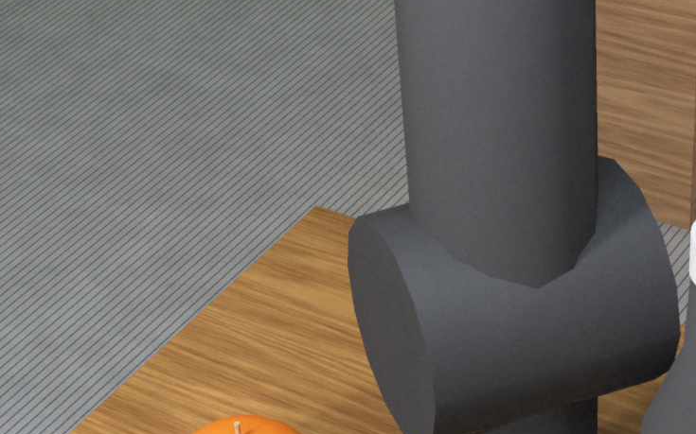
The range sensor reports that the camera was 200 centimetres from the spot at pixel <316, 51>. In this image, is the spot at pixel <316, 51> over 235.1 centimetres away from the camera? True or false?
False.
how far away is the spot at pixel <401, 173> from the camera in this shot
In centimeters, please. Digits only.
180.4
